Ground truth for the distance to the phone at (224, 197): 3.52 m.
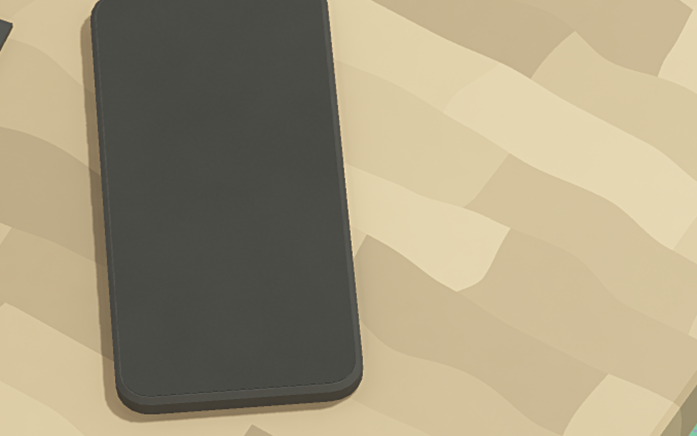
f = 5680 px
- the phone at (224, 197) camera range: 3.52 m
